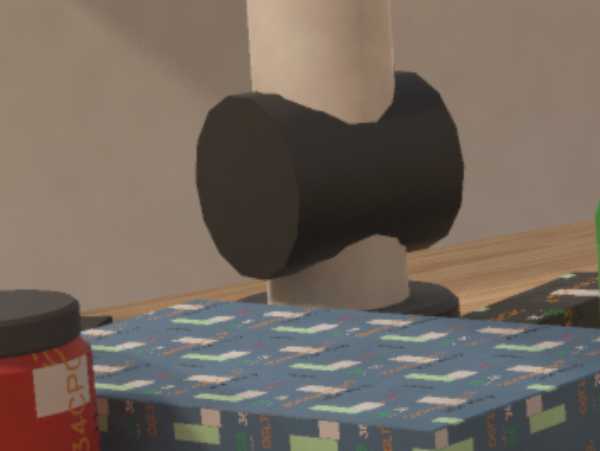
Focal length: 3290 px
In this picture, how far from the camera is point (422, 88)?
around 165 centimetres

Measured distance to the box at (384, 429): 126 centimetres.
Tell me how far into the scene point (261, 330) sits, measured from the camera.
around 147 centimetres

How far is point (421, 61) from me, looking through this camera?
around 221 centimetres

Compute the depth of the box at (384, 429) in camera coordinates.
126 centimetres

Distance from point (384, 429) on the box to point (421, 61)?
around 97 centimetres

